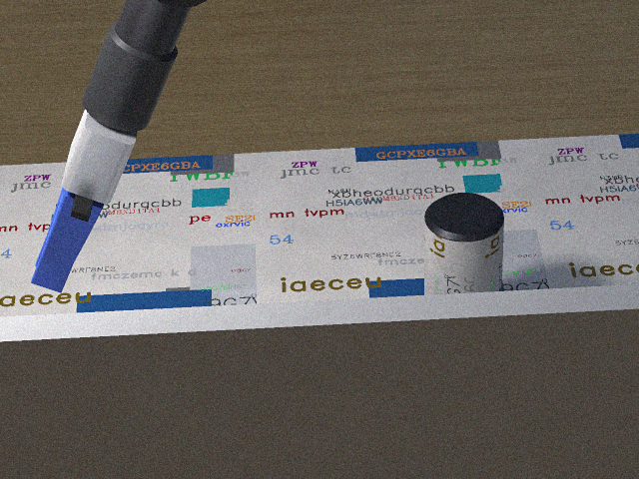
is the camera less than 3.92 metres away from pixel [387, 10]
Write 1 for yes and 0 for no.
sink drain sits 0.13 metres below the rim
1
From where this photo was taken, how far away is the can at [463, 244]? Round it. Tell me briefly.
Maybe 1.56 metres.
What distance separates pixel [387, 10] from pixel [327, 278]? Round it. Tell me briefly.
Estimated: 1.66 metres.
